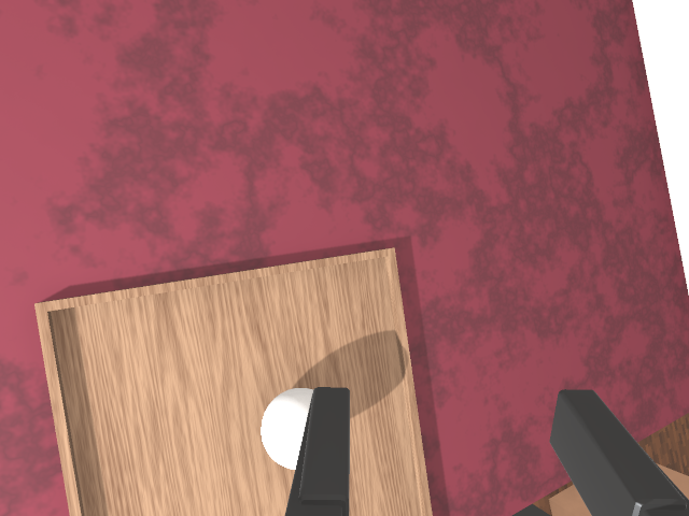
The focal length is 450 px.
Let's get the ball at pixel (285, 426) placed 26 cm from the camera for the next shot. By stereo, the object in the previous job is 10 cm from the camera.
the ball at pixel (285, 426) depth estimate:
31 cm
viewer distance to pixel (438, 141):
42 cm
